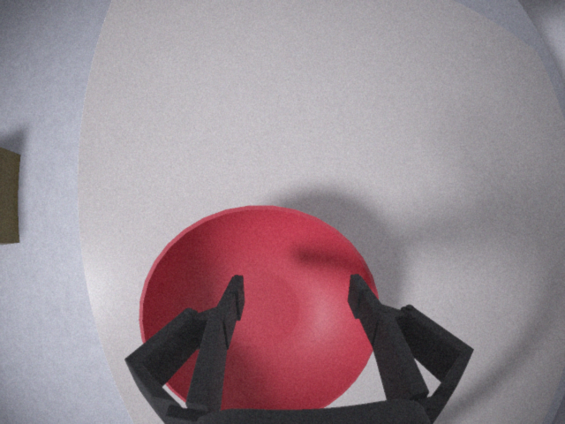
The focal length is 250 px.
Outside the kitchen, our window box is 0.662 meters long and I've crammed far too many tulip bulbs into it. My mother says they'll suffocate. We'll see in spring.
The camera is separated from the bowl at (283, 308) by 0.227 meters.
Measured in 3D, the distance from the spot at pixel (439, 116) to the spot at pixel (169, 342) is 0.366 meters.
